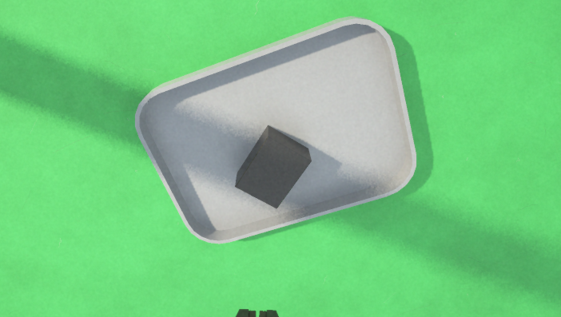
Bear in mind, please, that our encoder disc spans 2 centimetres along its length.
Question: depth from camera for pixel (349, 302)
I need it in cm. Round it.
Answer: About 38 centimetres.

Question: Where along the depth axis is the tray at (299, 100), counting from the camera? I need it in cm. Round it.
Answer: I'd estimate 30 centimetres.

